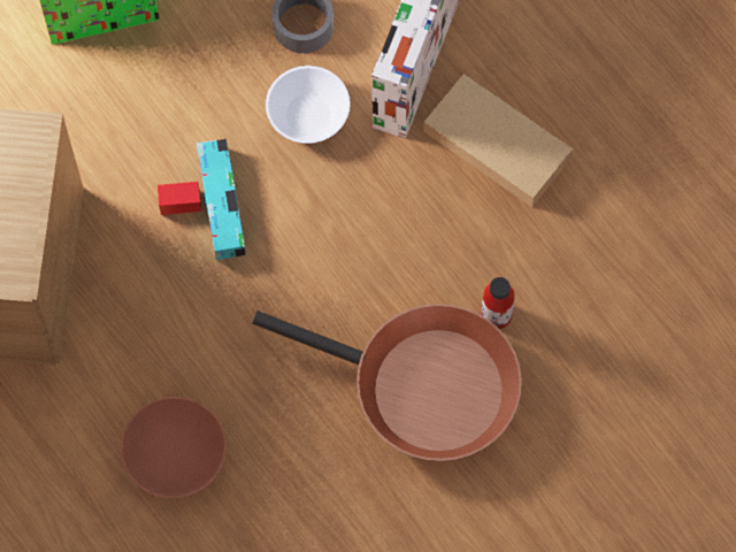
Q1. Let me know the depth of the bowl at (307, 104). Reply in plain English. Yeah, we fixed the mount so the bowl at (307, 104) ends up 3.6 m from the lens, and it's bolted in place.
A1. The bowl at (307, 104) sits 3.6 m from the camera.

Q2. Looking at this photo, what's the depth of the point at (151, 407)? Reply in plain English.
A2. The depth at the point at (151, 407) is 3.42 m.

